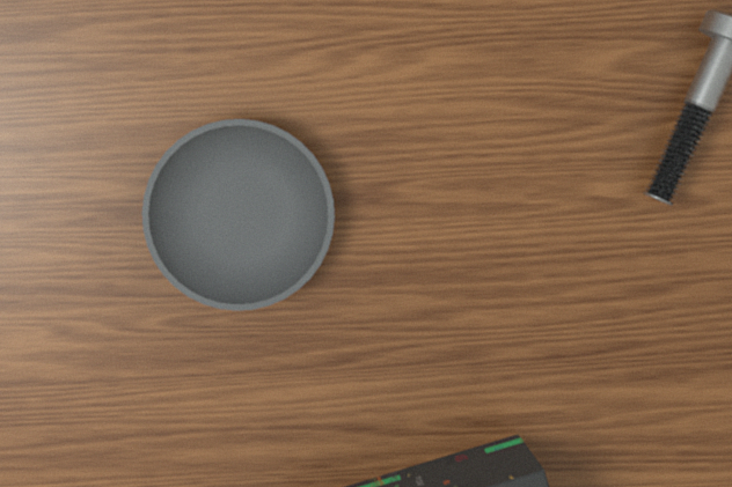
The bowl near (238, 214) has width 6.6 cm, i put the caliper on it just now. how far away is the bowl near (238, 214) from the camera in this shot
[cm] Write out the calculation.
Physical size ≈ 6.6 cm (given)
Endpoints: (143, 215), (334, 215)
Apparent size = 334 - 143 = 191 px
Focal length ≈ 1700 px
Distance = focal length · physical size / apparent size = 1700 · 6.6 / 191 = 58.7 cm
